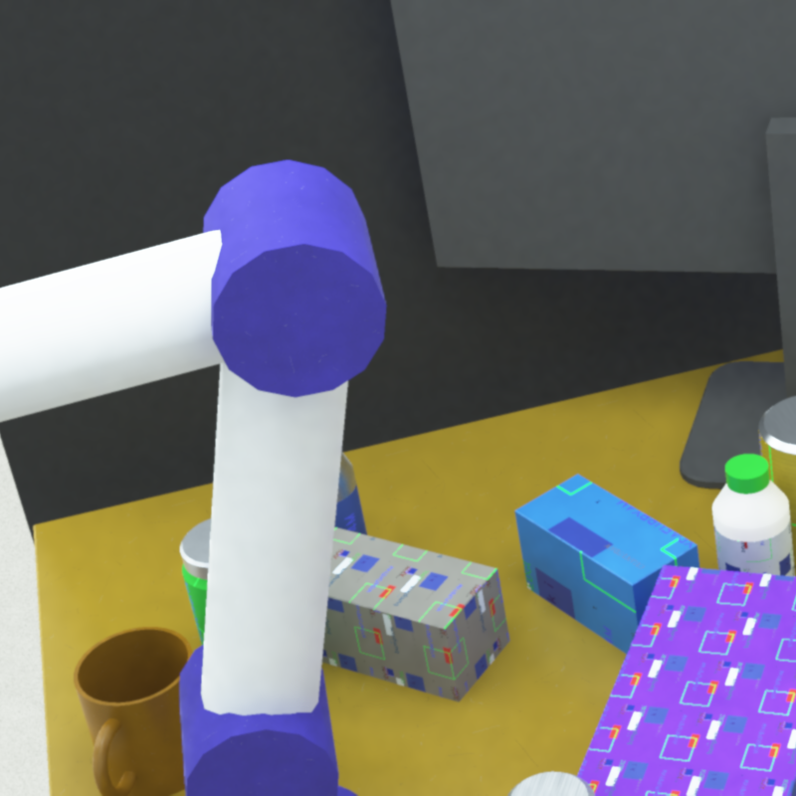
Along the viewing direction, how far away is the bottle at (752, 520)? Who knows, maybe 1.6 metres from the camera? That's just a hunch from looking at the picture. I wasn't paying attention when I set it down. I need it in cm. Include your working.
Actual size ≈ 5.3 cm
Edge pixels: (713, 520), (789, 513)
Apparent size = √((789 − 713)² + (520 − 513)²) = 76 px
Focal length ≈ 2240 px
Depth = focal length × actual size / apparent size = 2240 × 5.3 / 76 = 156.2 cm
